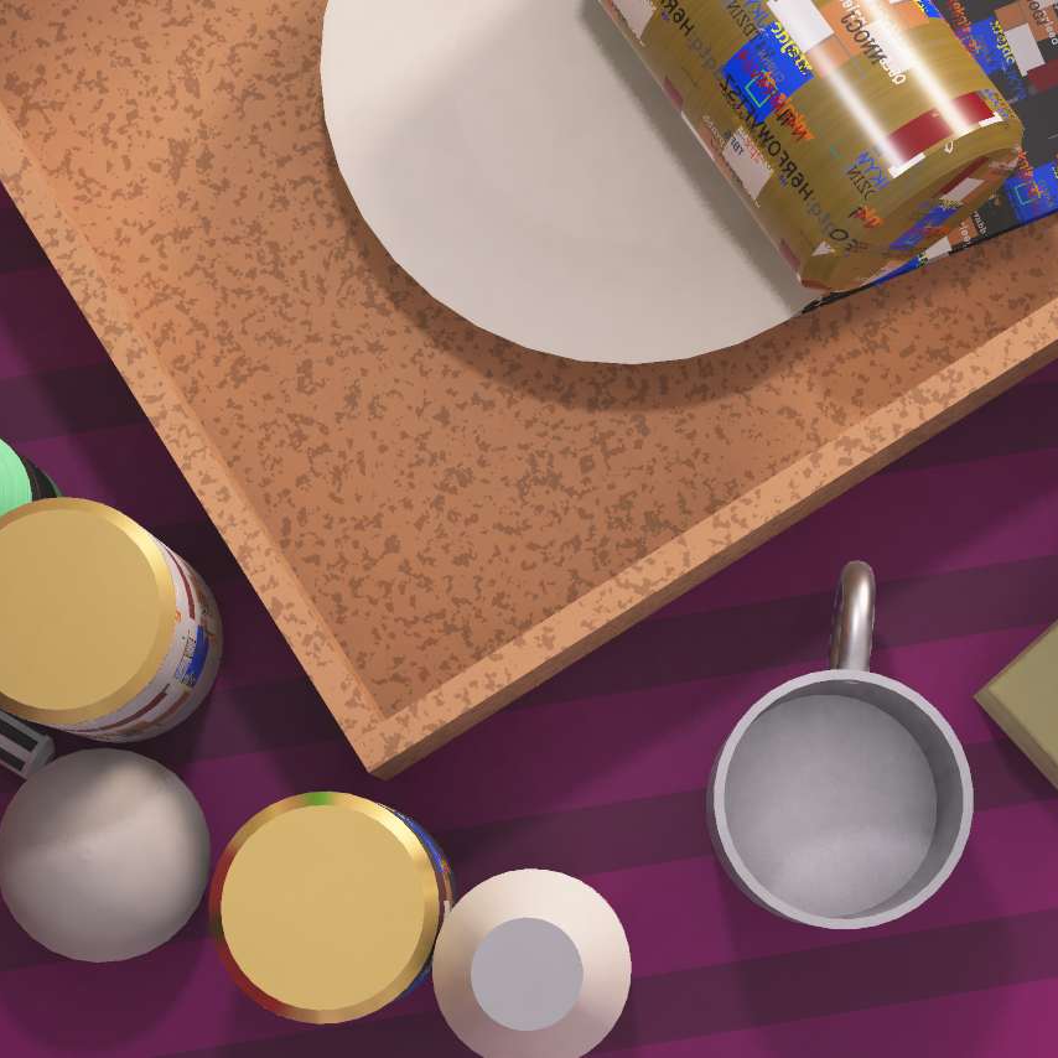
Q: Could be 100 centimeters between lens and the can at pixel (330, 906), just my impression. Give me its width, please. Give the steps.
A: Distance ≈ 90.8 cm
Endpoints: (217, 868), (433, 947)
Size in pixels = √((433 − 217)² + (947 − 868)²) = 230 px
Focal length ≈ 3190 px
Real size = distance × size in pixels / focal length = 90.8 × 230 / 3190 = 6.5 cm
